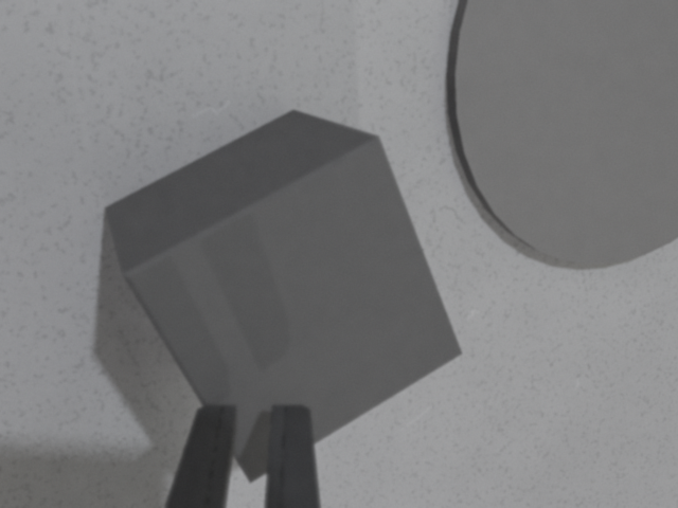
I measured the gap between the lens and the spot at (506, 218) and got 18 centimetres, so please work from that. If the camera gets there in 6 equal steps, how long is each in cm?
3
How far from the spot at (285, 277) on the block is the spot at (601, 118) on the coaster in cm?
11.1
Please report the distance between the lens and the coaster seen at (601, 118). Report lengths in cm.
18.2
